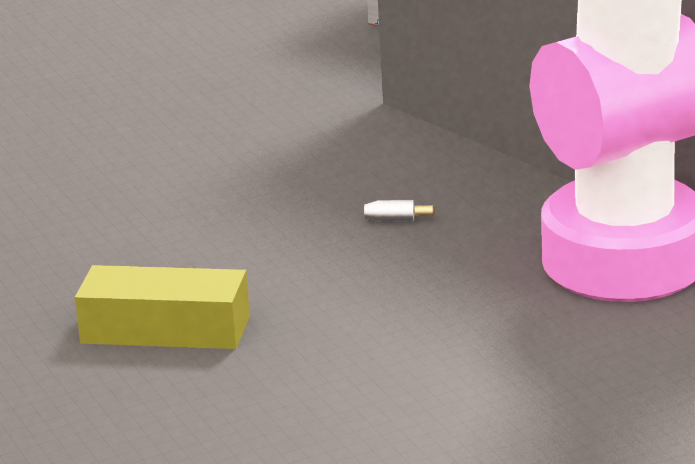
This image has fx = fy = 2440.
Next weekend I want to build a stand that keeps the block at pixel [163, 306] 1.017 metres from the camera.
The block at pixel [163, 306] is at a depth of 1.171 metres.
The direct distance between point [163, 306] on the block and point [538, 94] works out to 0.21 metres.
